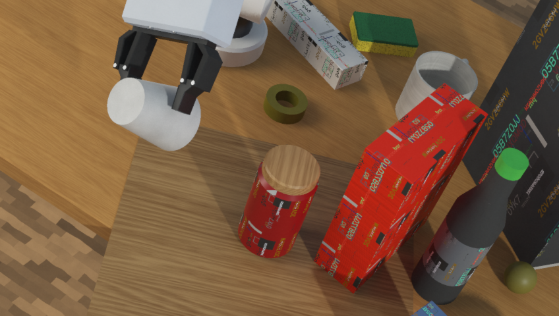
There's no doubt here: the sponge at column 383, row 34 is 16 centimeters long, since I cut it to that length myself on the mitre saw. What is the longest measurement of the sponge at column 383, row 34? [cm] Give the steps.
True size = 16.0 cm (from the question)
Answer: 16.0 cm
